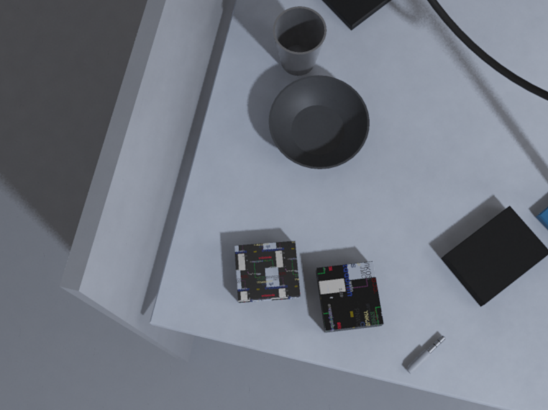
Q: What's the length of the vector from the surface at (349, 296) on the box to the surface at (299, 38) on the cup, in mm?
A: 386
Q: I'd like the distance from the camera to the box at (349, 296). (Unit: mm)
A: 1044
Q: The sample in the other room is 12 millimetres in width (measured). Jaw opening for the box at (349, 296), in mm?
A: 77
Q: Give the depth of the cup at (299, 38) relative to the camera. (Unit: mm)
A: 1177
